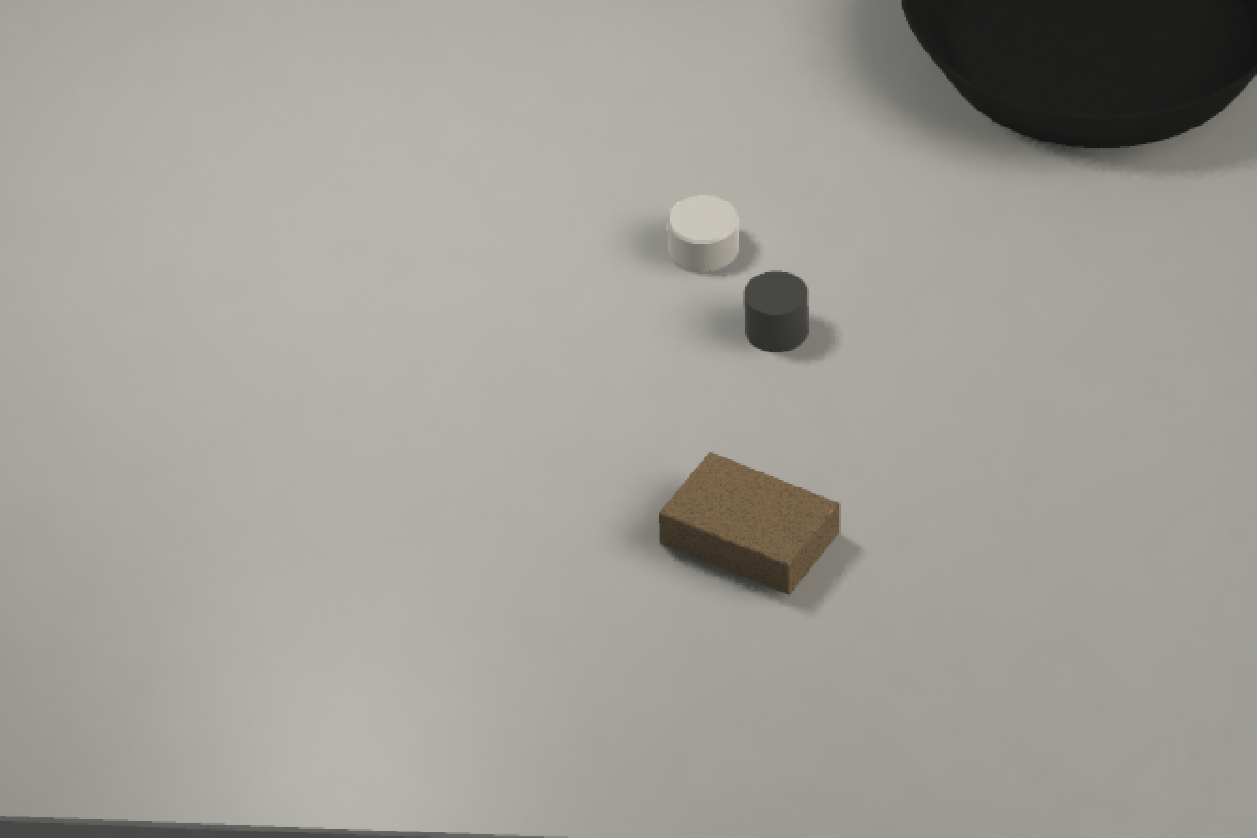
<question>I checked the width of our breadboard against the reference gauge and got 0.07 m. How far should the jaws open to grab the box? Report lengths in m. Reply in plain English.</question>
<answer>Measured across, the box comes to 0.06 m.</answer>
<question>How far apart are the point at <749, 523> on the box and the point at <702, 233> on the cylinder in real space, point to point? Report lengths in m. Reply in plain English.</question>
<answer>The segment joining the point at <749, 523> on the box and the point at <702, 233> on the cylinder has a length of 0.24 m.</answer>
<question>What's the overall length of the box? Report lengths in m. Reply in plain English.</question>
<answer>The span of the box along its longest direction is 0.09 m.</answer>
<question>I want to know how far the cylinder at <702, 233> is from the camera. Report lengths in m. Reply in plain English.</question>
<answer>The z-distance from the camera to the cylinder at <702, 233> is 3.97 m.</answer>
